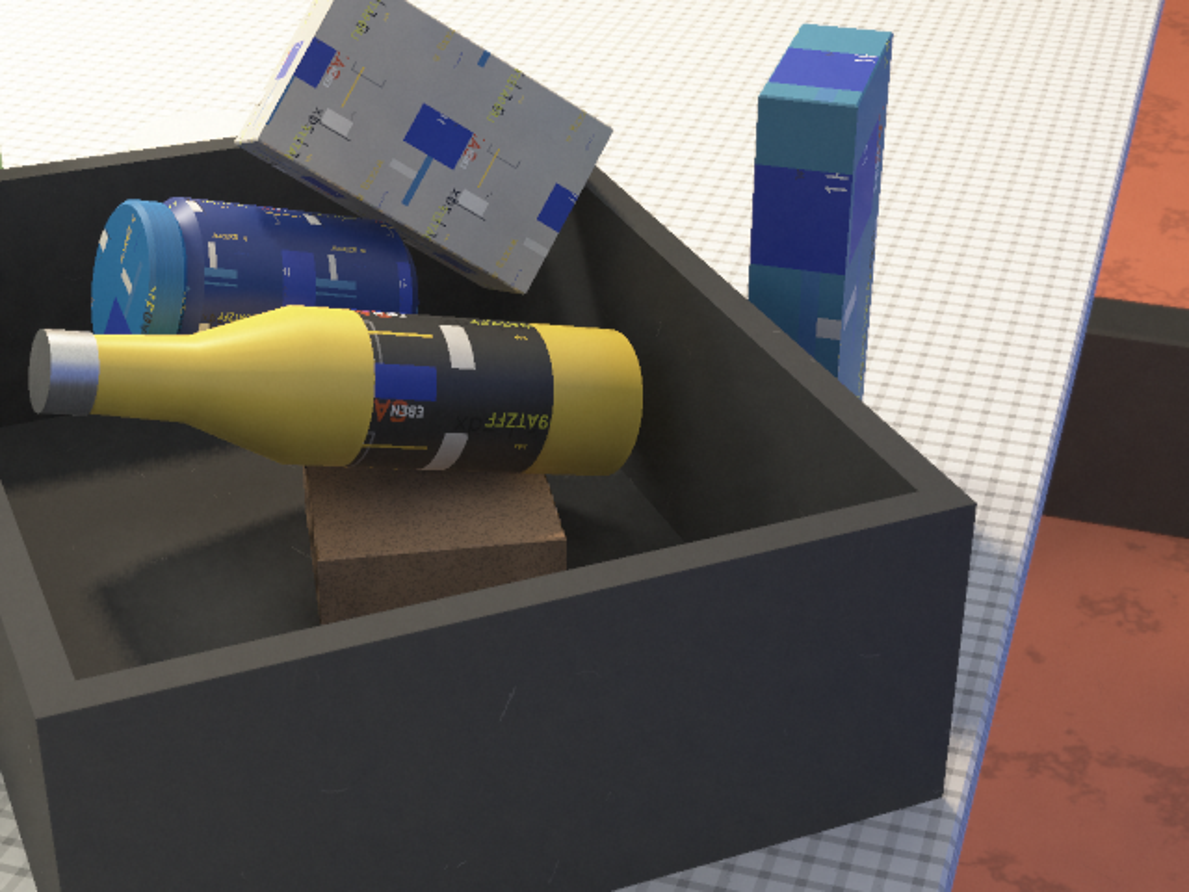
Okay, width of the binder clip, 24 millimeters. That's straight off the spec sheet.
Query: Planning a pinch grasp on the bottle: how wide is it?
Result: Roughly 58 millimeters
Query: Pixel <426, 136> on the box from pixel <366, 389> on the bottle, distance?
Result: Roughly 122 millimeters
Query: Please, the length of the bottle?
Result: Roughly 234 millimeters
